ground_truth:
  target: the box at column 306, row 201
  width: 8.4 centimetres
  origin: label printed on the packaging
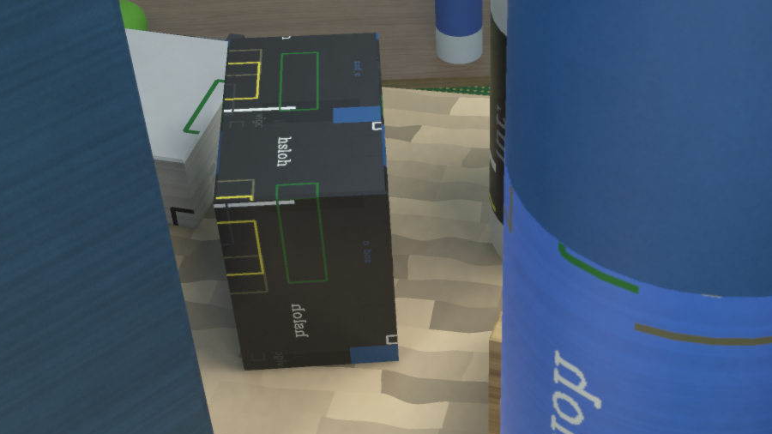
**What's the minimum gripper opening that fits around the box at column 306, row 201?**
8.4 centimetres

